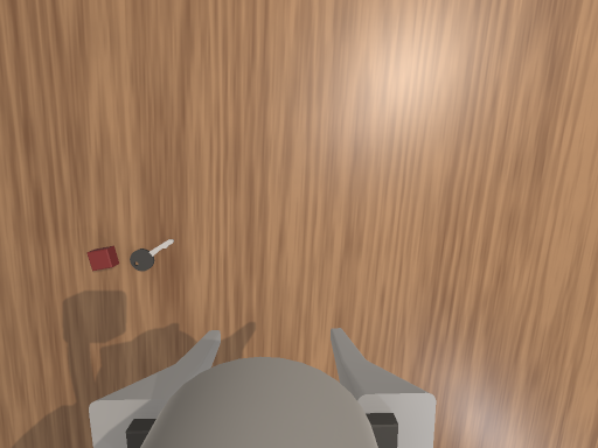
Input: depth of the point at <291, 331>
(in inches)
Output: The scene depth at the point at <291, 331> is 12.5 inches.
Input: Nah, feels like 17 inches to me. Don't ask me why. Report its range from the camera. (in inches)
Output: Along the camera's viewing axis, the point at <291, 331> is 12.5 inches out.
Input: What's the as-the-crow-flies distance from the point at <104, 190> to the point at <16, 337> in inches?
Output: The direct distance between the point at <104, 190> and the point at <16, 337> works out to 6.9 inches.
